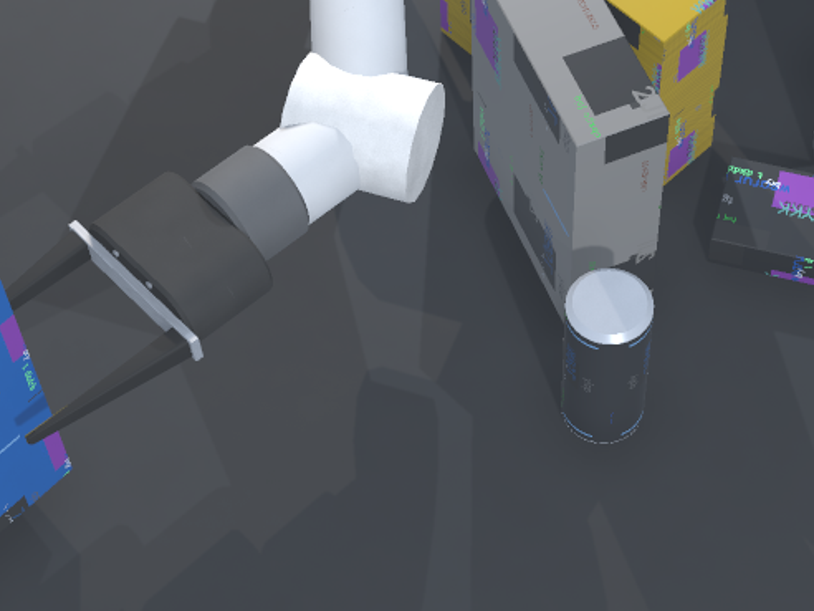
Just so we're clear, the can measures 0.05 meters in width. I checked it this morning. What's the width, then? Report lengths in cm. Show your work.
Actual size ~ 5.0 cm (as stated)
Answer: 5.0 cm
